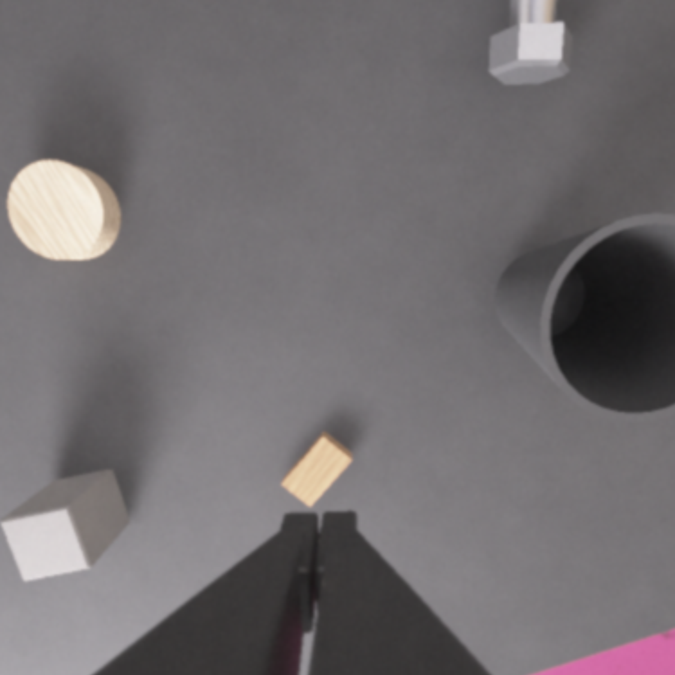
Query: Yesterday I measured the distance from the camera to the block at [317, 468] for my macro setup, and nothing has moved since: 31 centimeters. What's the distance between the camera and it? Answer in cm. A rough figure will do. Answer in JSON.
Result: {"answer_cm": 31}
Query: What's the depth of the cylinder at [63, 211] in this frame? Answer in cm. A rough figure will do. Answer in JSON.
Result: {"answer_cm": 29}
